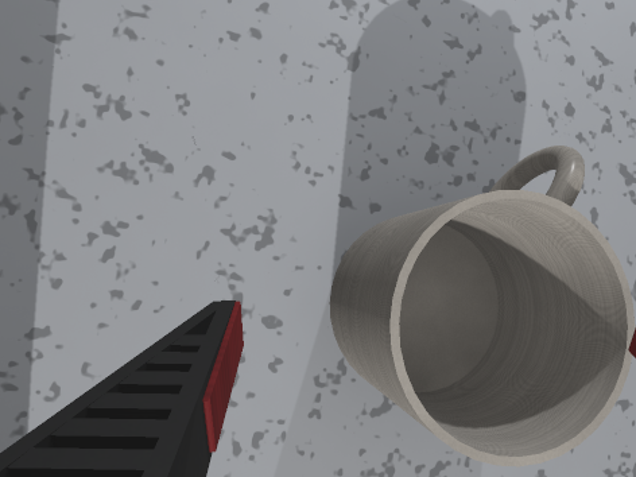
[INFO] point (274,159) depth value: 9 in
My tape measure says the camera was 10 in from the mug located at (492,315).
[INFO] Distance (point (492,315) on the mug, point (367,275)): 4 in
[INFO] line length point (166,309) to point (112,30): 5 in
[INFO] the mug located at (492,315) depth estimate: 10 in
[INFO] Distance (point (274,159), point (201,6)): 3 in
